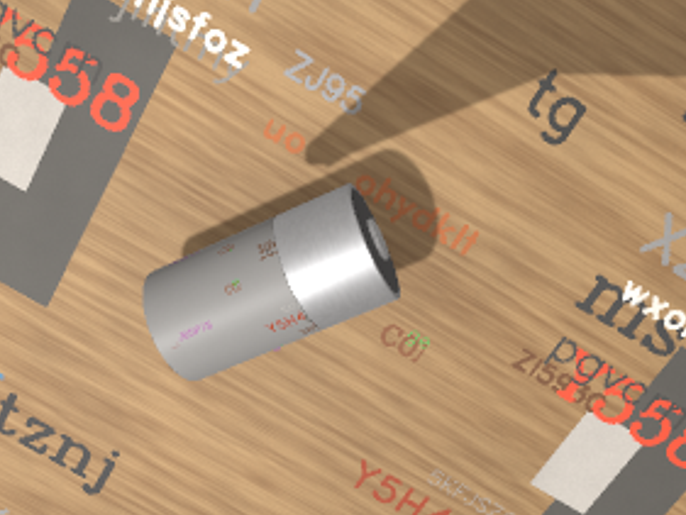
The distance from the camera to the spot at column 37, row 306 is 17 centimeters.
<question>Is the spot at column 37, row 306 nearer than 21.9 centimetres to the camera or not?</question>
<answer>Yes.</answer>
